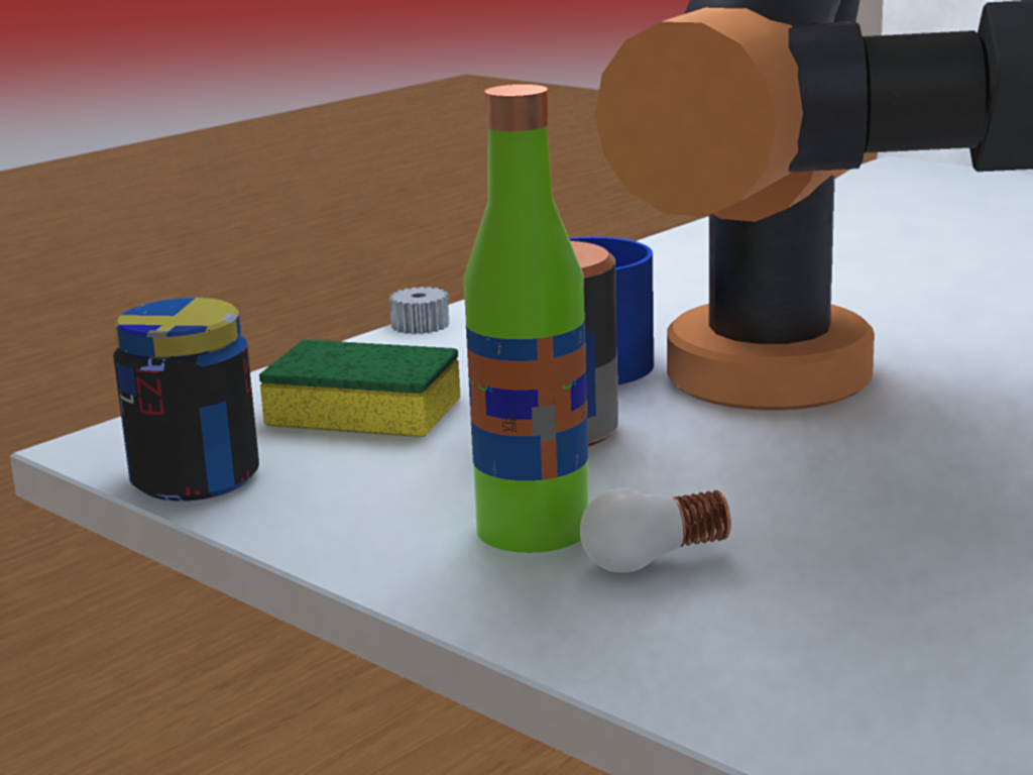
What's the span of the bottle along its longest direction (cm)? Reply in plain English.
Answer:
Along its longest axis, the bottle measures 23.5cm.
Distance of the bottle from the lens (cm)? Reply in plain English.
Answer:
The camera sees the bottle at a depth of 79.9cm.
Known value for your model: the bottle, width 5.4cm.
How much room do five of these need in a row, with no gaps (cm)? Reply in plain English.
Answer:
It works out to 27cm.
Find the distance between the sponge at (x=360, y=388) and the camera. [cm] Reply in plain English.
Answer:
The sponge at (x=360, y=388) is at a depth of 92.5cm.
